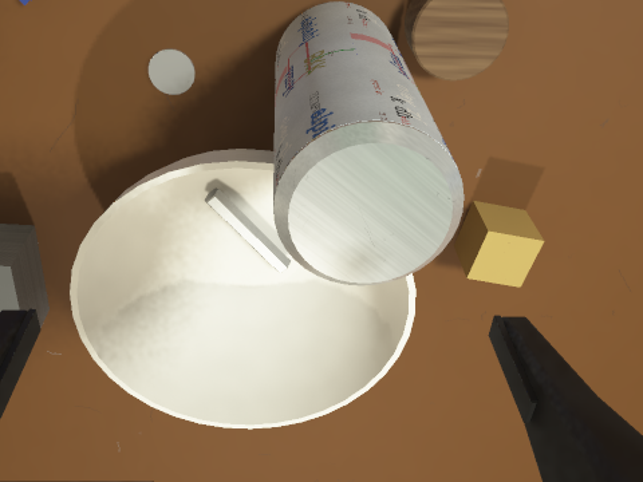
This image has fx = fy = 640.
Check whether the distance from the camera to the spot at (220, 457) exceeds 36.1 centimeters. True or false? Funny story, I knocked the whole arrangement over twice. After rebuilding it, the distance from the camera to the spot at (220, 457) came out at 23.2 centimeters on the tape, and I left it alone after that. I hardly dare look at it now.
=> False
